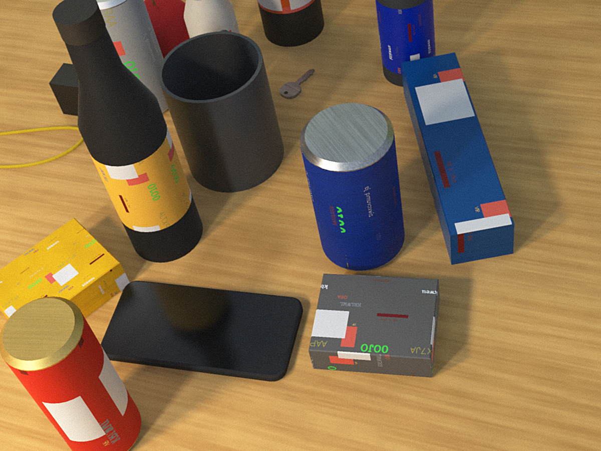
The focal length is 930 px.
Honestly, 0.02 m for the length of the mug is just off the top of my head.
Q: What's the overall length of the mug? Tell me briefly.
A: It's 0.134 m long.
